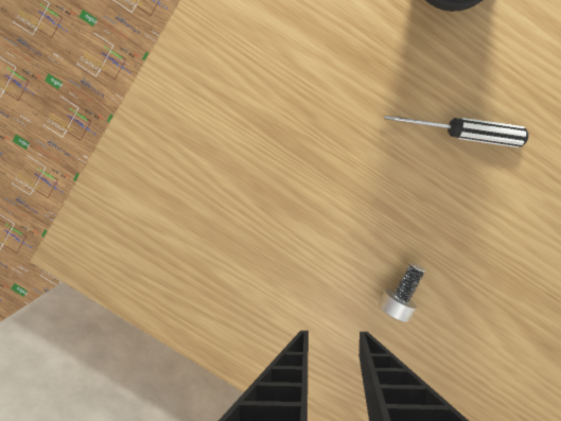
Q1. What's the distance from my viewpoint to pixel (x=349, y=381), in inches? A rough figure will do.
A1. About 21 inches.

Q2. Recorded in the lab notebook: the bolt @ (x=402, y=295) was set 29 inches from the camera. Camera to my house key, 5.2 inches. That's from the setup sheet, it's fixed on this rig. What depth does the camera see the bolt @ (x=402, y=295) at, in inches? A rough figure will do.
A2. 29 inches.

